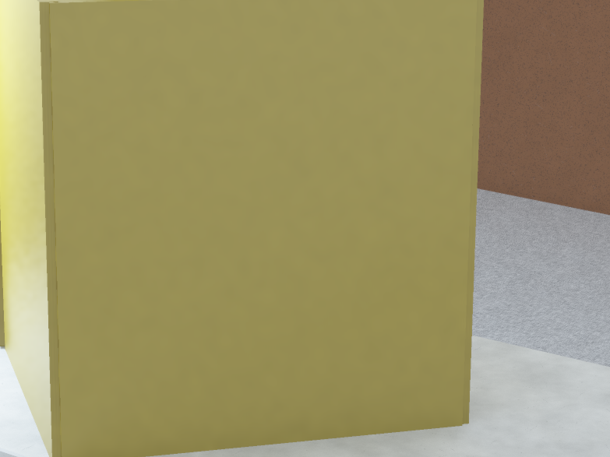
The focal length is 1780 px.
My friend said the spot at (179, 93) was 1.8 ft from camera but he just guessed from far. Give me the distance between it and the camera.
The spot at (179, 93) sits about 4.7 ft away.

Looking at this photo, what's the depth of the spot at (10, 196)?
About 5.5 ft from the camera.

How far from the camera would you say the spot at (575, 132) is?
The depth is 18.6 ft.

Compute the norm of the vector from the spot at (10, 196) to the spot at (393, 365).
Around 1.3 ft.

